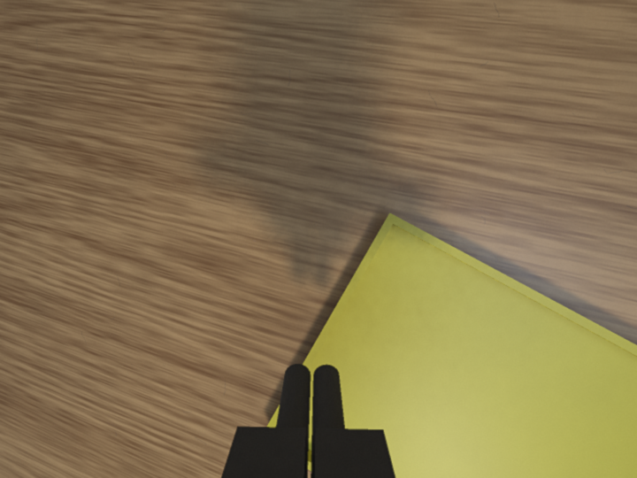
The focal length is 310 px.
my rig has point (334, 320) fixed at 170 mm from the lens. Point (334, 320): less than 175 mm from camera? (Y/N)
Y
